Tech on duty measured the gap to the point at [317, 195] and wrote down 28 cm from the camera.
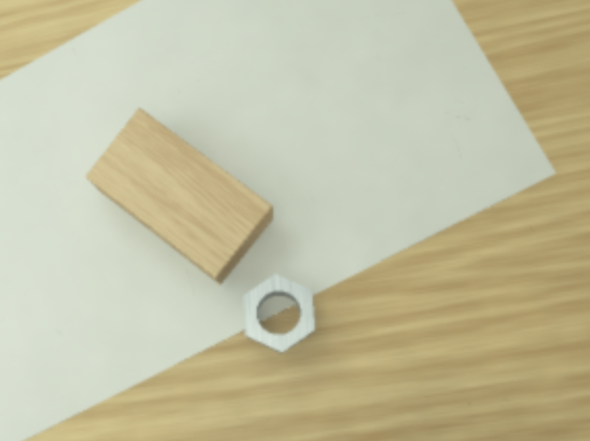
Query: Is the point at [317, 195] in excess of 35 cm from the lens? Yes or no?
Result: no
